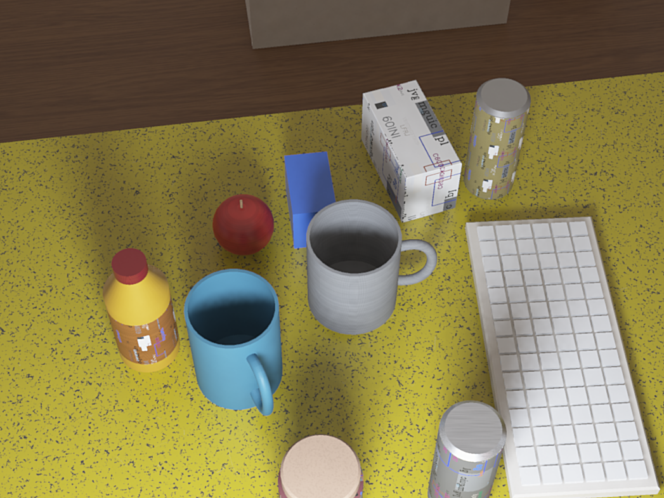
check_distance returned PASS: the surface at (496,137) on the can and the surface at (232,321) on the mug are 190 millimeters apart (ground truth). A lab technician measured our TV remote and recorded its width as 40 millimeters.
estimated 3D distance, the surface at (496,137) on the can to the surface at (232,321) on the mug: 190 millimeters
